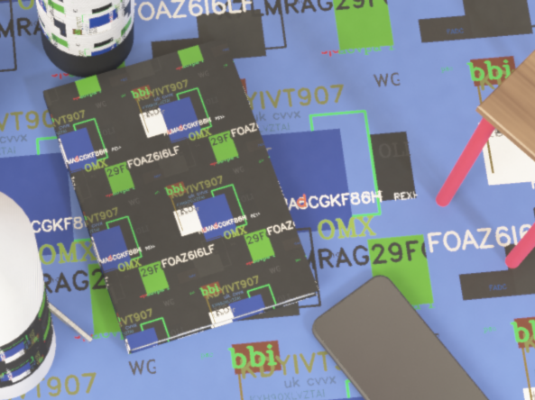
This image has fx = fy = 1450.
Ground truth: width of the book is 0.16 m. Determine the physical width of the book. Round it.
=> 0.16 m
